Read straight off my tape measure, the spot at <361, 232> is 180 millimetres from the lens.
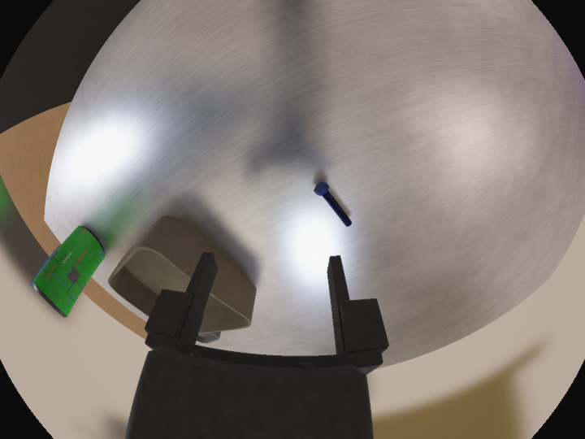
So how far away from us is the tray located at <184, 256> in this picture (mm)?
162
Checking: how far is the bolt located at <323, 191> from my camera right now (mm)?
145
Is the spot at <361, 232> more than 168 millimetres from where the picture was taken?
Yes.
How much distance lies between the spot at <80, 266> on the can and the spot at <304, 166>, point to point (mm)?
326
